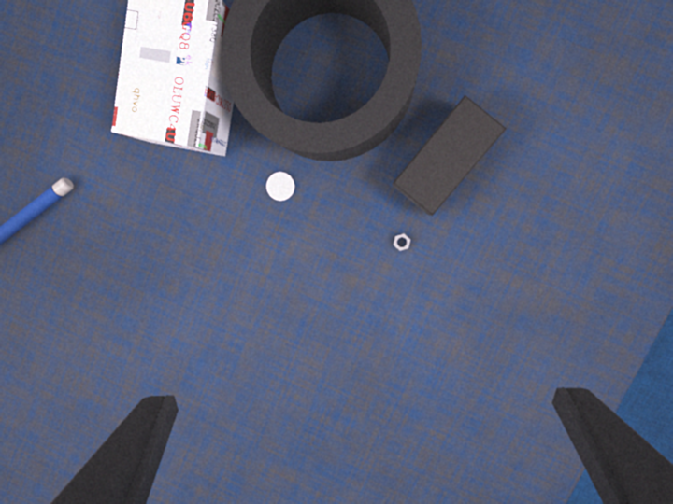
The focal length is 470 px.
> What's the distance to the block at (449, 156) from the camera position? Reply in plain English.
Estimated at 26.6 cm.
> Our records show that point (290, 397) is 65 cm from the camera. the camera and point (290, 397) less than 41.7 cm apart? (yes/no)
no
